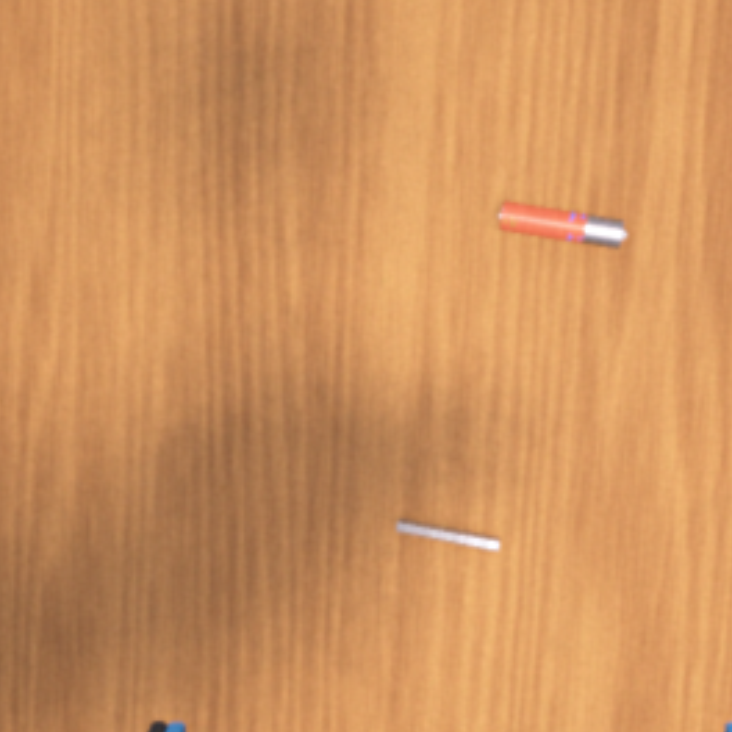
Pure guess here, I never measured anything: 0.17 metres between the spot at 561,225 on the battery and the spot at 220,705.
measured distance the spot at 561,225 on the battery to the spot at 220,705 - 0.229 metres
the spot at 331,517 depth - 0.402 metres
